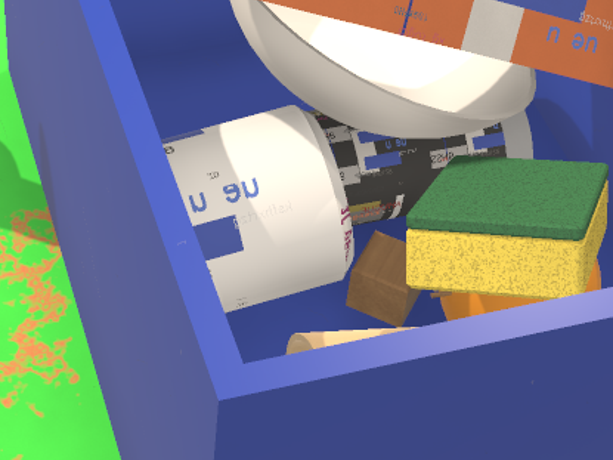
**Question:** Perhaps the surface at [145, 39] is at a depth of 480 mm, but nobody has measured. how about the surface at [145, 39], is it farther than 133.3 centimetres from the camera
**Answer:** No

